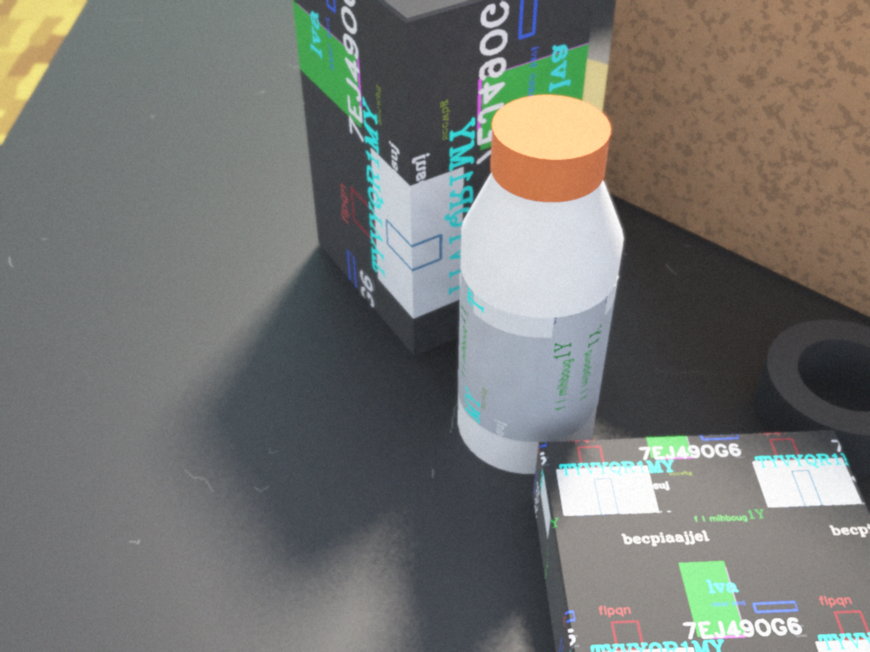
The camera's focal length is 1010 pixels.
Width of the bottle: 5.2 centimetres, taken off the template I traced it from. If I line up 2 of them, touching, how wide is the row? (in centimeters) 10.4 centimetres
